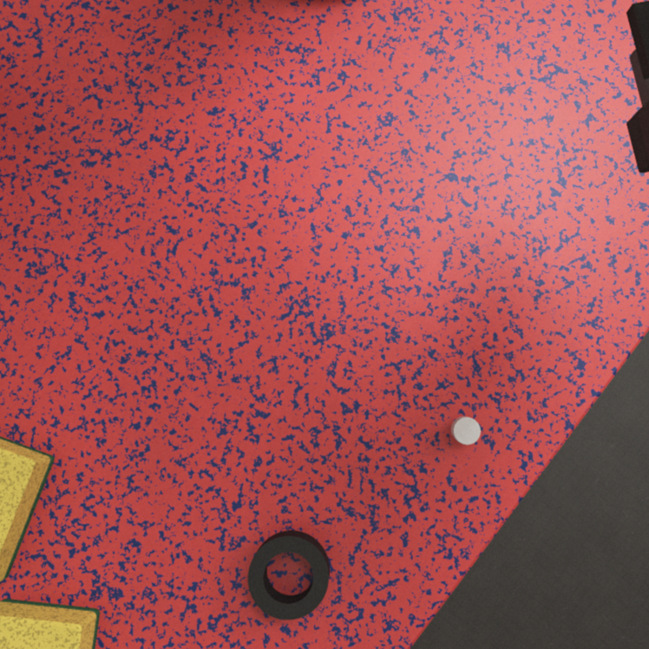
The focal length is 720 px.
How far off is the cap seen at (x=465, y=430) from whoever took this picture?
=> About 0.473 m from the camera.
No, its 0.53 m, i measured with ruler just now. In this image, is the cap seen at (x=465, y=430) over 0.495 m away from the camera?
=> yes
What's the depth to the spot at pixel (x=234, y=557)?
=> It's 0.546 m away.
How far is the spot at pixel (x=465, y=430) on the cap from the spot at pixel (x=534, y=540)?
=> 0.864 m
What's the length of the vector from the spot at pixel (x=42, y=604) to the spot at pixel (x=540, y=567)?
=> It comes to 0.978 m.
